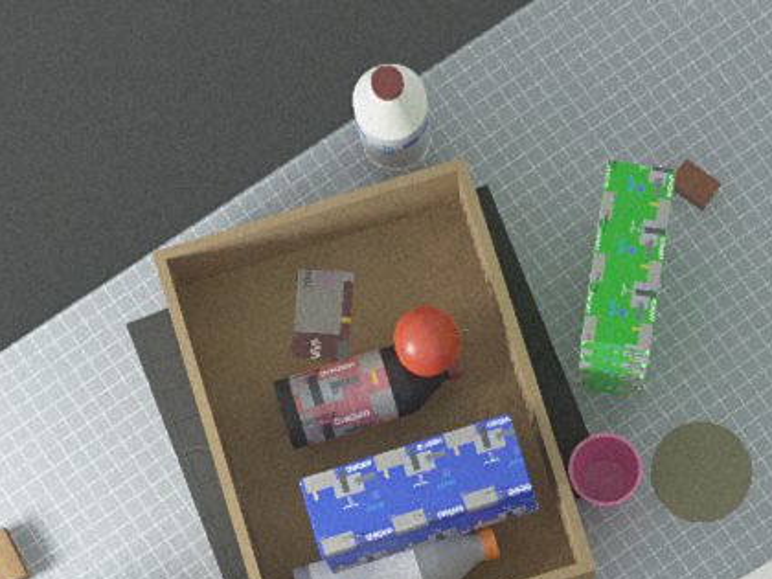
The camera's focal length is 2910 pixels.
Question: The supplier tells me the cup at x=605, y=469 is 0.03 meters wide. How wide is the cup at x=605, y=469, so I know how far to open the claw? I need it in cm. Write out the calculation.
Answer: Physical span ~ 3.0 cm (given)
There's nothing to calculate: the width is 3.0 cm.
